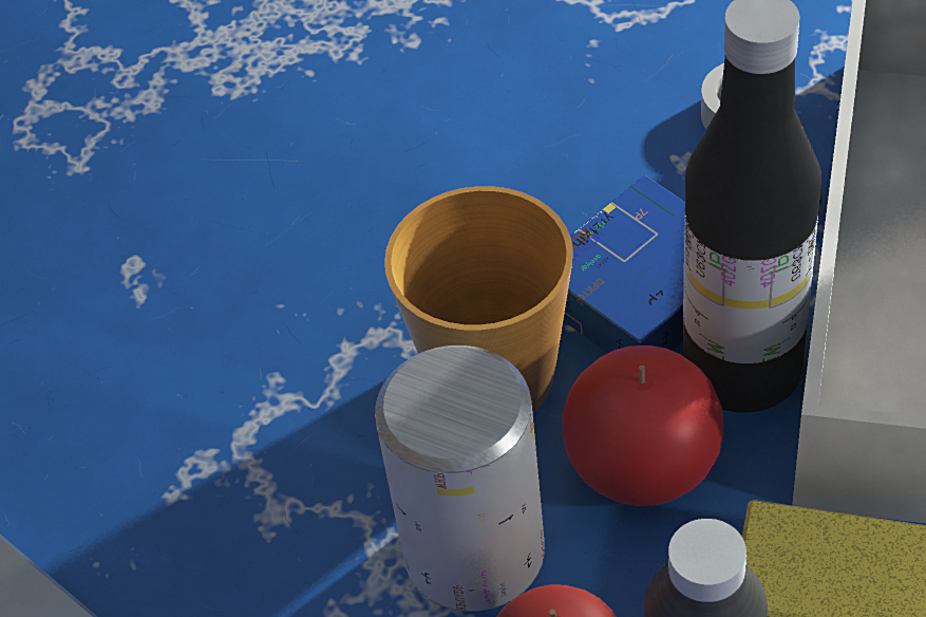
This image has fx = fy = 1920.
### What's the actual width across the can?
6.4 centimetres

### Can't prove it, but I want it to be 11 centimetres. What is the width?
6.4 centimetres

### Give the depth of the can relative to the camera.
79.1 centimetres

